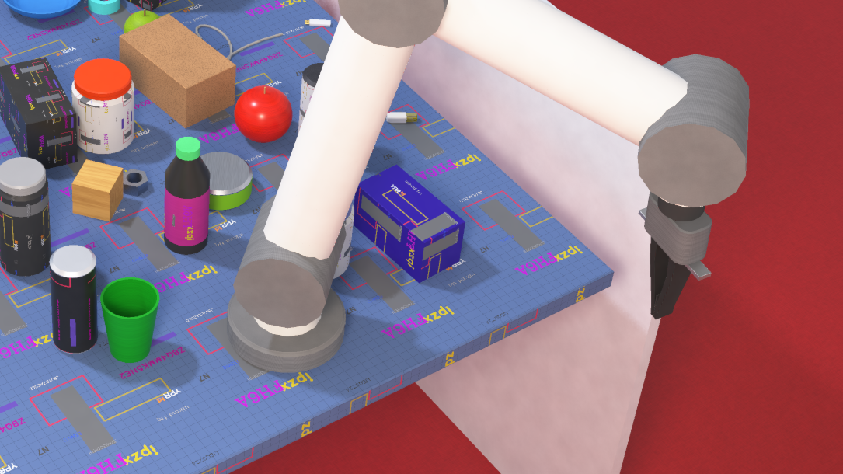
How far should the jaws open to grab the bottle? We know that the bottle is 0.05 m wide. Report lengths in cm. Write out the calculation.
Physical size = 5.0 cm (your figure)
So the width is 5.0 cm.
